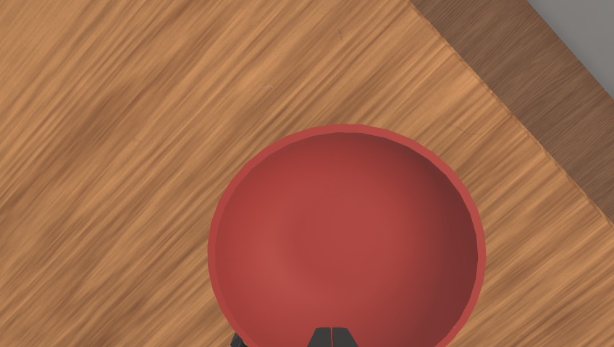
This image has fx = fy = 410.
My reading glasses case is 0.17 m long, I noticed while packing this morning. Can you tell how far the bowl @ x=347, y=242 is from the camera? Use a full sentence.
Seen from the camera, the bowl @ x=347, y=242 lies at a depth of 0.181 m.
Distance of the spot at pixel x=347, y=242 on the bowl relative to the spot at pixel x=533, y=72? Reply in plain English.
Straight-line distance, the spot at pixel x=347, y=242 on the bowl to the spot at pixel x=533, y=72: 0.75 m.
